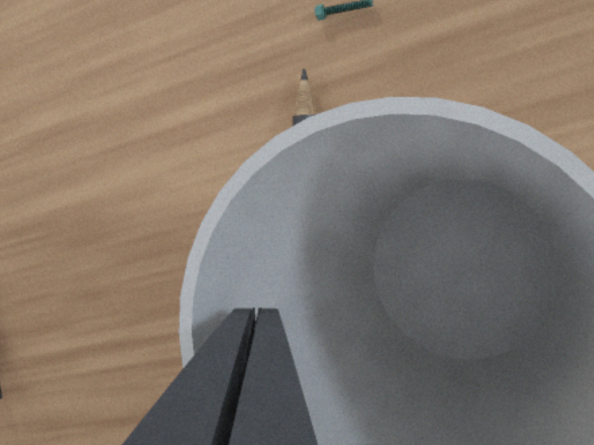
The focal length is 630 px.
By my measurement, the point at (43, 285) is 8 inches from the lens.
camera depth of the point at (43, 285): 8 inches
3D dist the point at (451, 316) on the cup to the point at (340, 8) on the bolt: 3 inches
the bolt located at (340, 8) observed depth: 6 inches
